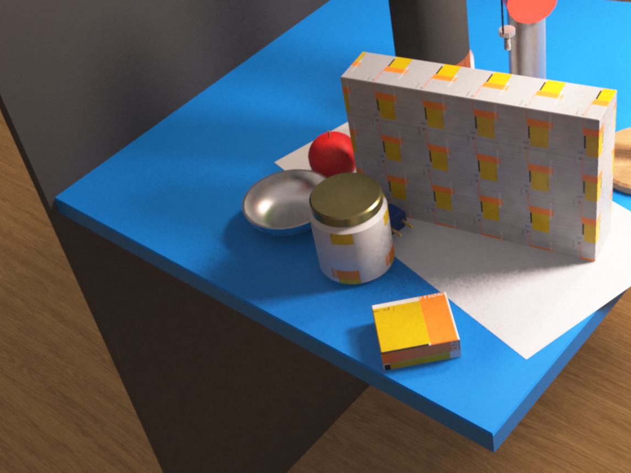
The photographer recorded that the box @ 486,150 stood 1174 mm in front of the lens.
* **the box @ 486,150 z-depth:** 1174 mm
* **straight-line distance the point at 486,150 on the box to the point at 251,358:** 975 mm
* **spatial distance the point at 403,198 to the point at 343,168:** 113 mm
